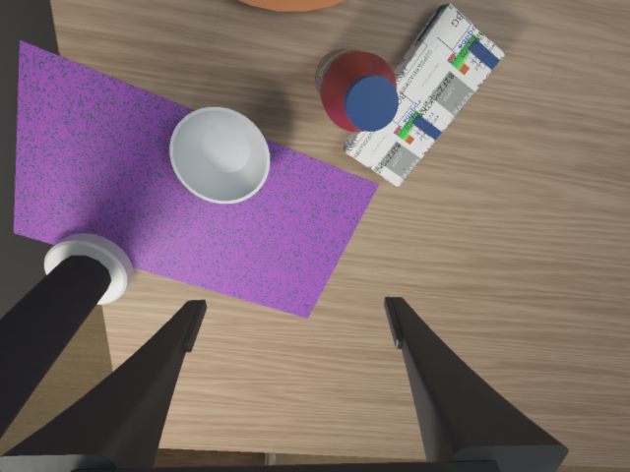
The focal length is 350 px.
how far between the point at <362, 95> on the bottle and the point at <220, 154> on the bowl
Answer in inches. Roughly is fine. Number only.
8
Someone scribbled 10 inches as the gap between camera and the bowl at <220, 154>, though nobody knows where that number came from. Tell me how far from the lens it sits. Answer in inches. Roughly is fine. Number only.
14
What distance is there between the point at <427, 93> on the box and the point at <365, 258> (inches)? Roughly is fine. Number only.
8
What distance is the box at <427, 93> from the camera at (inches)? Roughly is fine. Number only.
13
